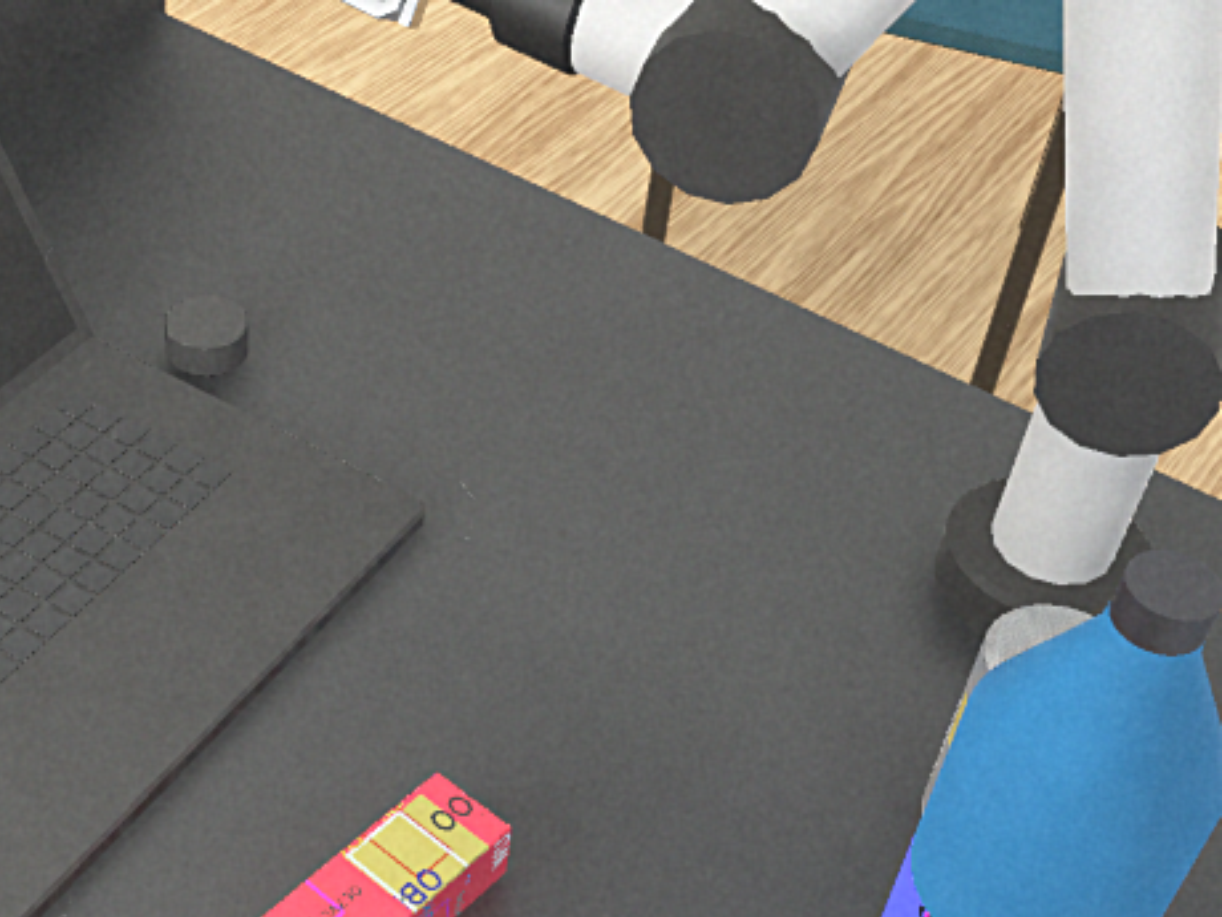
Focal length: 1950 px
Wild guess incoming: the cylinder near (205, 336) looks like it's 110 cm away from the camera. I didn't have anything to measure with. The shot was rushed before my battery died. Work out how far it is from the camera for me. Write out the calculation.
Physical size ≈ 4.7 cm
Opposite edges: (166, 334), (248, 334)
Apparent size = 248 − 166 = 82 px
Distance = focal length × physical size / apparent size = 1950 × 4.7 / 82 = 111.8 cm
